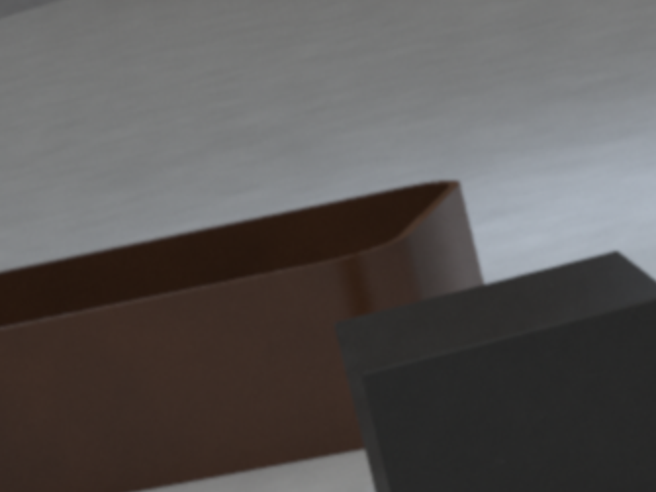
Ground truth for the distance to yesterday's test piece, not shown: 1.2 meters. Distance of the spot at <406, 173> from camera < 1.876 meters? No.
